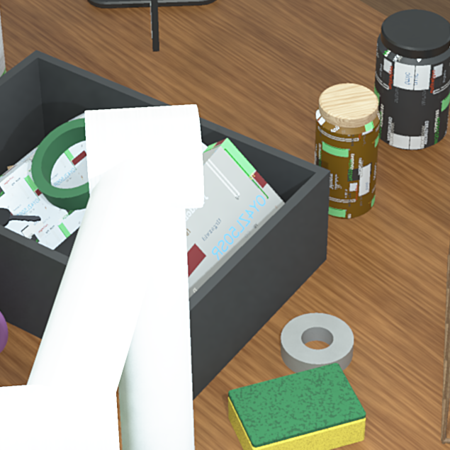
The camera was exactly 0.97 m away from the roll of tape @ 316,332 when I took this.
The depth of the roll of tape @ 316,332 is 0.97 m.
